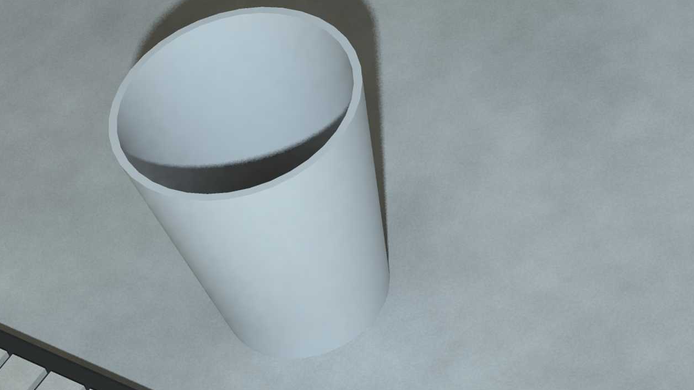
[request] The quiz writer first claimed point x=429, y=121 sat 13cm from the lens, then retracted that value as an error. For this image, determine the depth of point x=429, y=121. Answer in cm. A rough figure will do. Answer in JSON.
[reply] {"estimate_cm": 103}
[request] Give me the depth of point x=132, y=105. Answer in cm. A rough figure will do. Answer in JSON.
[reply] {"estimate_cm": 93}
